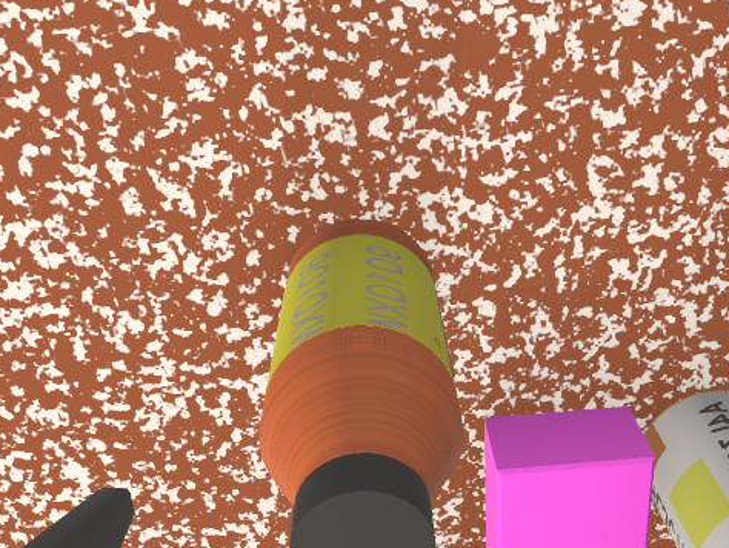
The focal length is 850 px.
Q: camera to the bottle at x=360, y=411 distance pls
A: 189 mm
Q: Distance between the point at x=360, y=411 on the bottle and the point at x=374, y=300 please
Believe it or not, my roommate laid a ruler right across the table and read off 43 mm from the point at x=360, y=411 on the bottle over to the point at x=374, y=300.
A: 43 mm
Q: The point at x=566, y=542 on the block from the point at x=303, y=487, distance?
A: 150 mm
